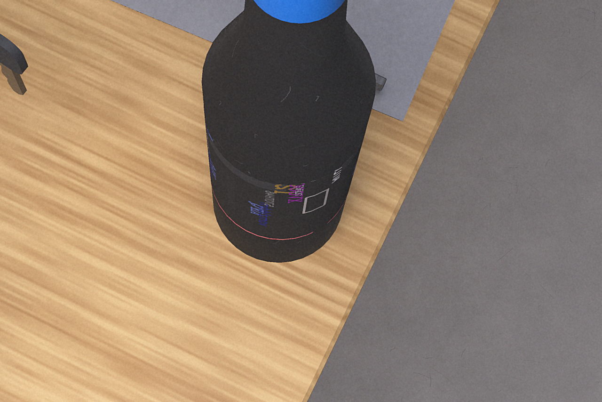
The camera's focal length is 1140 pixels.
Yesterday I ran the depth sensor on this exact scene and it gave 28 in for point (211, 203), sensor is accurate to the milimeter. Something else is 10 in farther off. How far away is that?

Going by the figure you gave, it's 38 in.

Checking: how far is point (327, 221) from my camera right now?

Measured from the camera, point (327, 221) is 25.5 in away.

